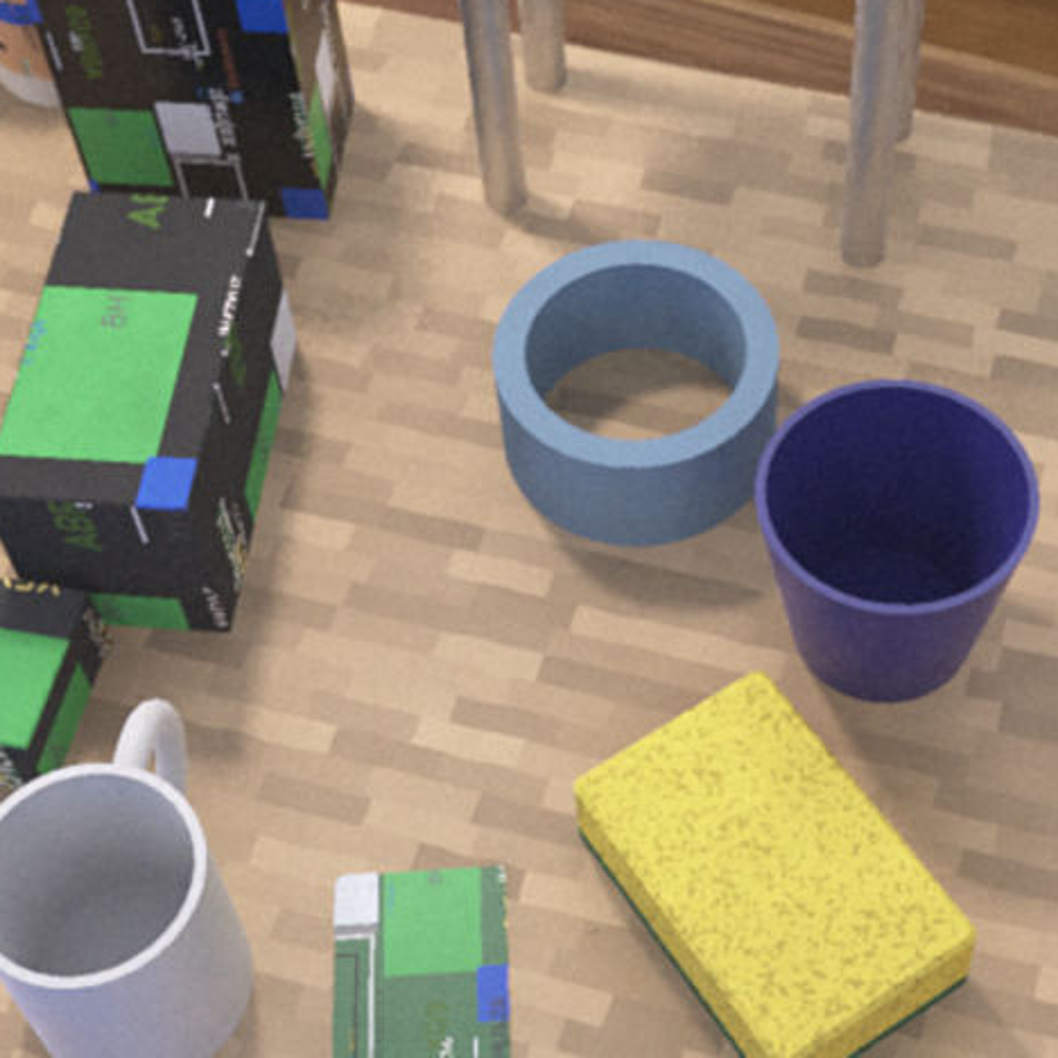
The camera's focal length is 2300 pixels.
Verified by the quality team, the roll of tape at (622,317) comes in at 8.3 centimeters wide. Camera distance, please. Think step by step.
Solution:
Actual size = 8.3 cm, as given
Edges: (498, 393), (776, 393)
Apparent size = 776 − 498 = 278 px
Distance = focal length × actual size / apparent size = 2300 × 8.3 / 278 = 68.7 cm
